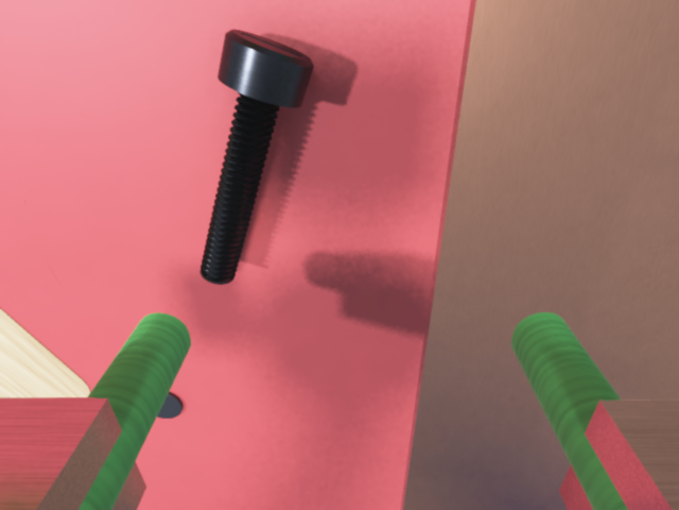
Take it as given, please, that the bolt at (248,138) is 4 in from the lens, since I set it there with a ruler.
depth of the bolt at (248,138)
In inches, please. 4 in
